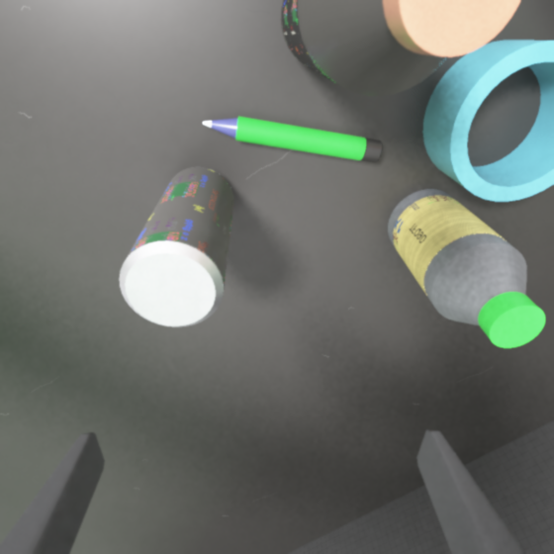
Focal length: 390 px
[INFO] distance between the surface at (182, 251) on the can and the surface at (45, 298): 9 inches
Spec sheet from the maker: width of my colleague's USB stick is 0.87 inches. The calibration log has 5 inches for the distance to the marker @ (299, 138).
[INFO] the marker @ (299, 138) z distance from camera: 5 inches
